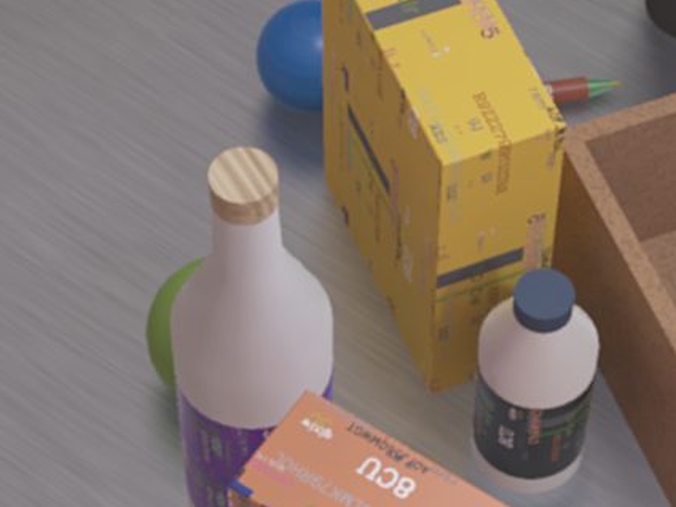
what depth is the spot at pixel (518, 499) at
1.38 m
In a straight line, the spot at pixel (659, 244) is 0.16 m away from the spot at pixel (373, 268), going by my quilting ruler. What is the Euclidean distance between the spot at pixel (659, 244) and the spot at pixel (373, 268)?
0.16 m
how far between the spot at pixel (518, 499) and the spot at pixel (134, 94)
0.34 m
